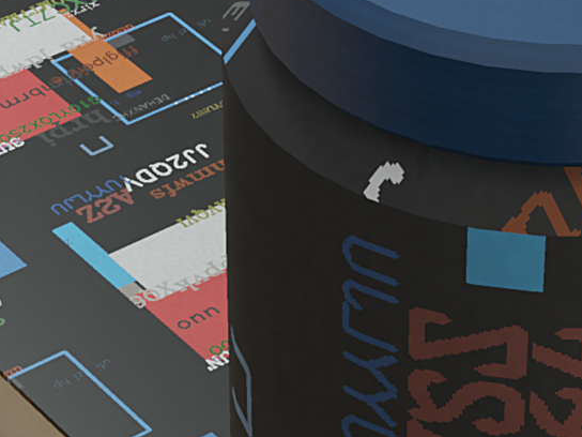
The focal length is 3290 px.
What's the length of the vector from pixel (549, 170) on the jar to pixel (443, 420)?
About 3.3 cm apart.

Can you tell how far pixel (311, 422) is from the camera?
Close to 36.2 cm.

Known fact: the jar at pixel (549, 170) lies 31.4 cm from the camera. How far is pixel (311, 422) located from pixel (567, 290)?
3.7 cm

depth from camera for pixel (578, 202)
It's 31.4 cm away.

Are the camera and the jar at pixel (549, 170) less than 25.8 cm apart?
no

